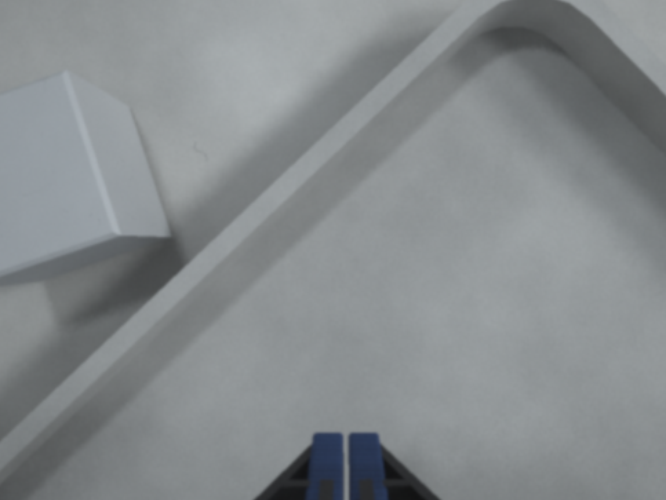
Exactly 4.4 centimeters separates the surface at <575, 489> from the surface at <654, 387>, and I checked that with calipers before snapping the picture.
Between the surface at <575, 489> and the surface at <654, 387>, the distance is 4.4 centimeters.
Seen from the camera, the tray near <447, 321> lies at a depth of 21.2 centimeters.
